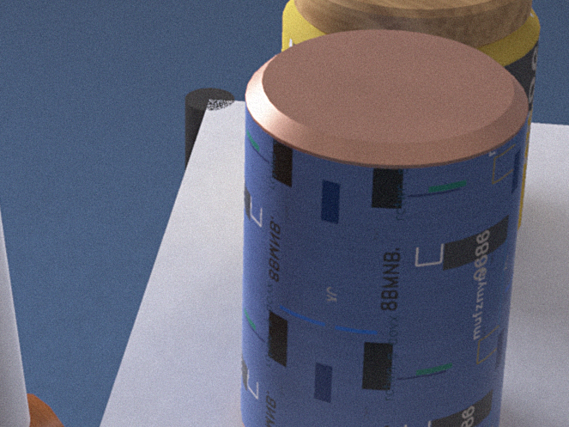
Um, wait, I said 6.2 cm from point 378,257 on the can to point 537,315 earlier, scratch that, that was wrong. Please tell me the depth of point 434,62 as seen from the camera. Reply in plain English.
Relative to the camera, point 434,62 sits at a depth of 55.4 cm.
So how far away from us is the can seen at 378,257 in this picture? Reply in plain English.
The camera is separated from the can seen at 378,257 by 52.6 cm.
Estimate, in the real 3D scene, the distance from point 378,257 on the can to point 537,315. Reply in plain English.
From point 378,257 on the can to point 537,315 it is 13.7 cm.
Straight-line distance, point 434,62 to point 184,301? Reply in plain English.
The direct distance between point 434,62 and point 184,301 works out to 13.9 cm.
